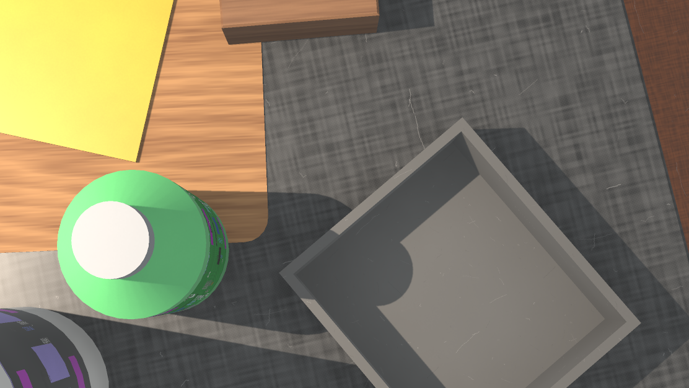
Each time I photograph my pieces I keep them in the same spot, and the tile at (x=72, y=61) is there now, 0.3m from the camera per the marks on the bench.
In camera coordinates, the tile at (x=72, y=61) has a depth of 0.3m.
